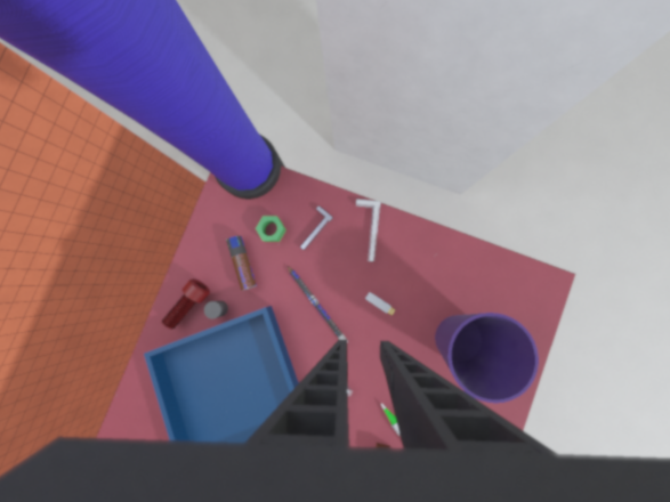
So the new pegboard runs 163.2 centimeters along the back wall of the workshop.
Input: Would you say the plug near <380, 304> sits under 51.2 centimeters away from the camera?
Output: Yes
